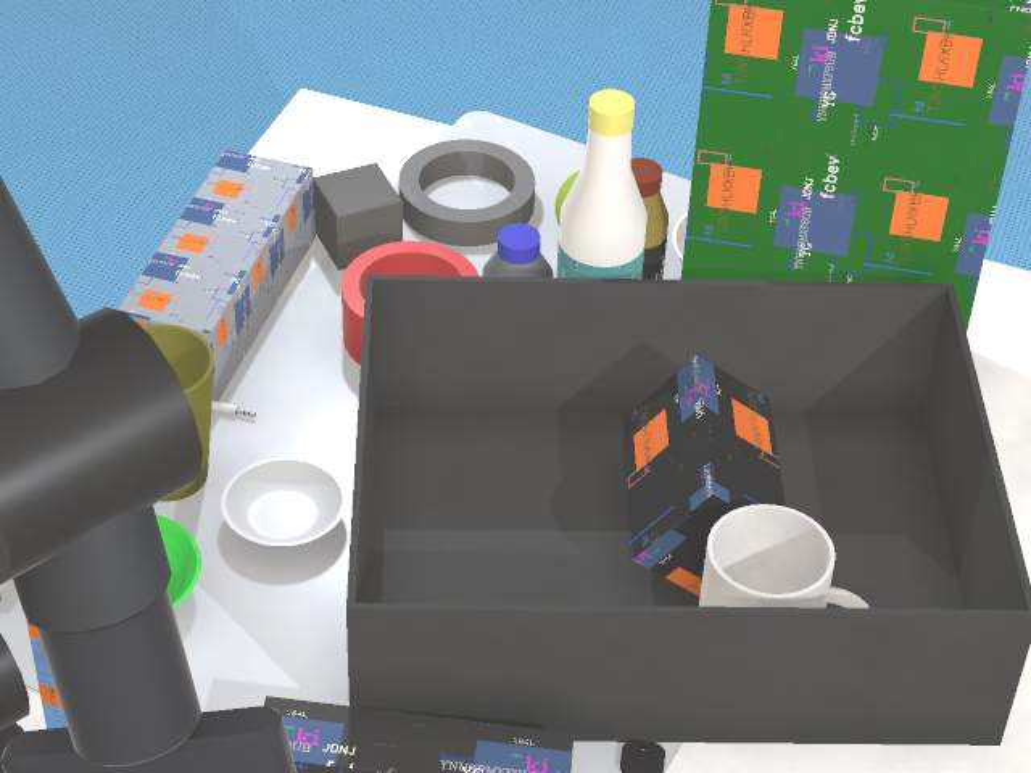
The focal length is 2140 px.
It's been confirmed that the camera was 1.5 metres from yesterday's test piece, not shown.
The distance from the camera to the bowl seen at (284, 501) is 1.4 metres.
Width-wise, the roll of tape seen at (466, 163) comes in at 0.1 metres.
